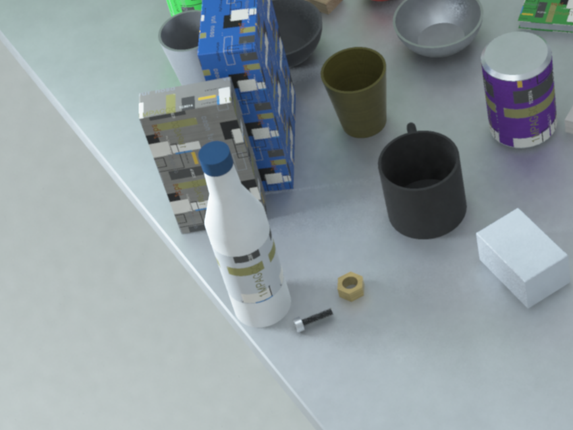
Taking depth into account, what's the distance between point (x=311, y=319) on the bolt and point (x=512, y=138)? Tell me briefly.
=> It's about 0.31m.
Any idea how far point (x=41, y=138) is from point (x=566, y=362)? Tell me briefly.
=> Roughly 1.73m.
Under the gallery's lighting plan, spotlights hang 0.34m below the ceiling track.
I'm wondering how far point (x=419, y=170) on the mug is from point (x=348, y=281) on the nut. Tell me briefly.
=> I get 0.16m.
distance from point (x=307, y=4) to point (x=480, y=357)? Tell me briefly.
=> roughly 0.53m
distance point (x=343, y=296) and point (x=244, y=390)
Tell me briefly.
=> They're about 0.97m apart.
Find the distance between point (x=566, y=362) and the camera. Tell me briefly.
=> The depth is 1.48m.
